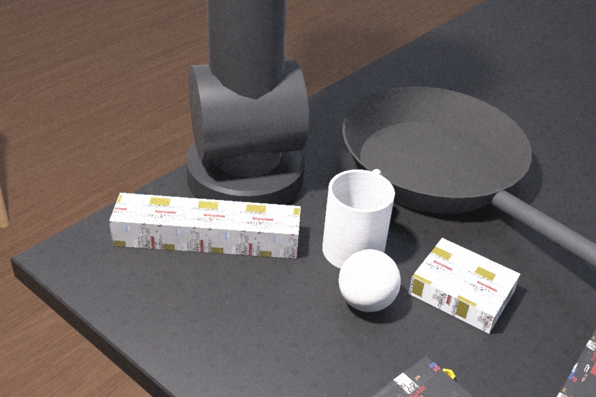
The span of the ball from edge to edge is 60 millimeters.
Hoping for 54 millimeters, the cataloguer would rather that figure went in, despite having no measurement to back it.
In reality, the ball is 60 millimeters wide.
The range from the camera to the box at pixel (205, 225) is 779 millimeters.
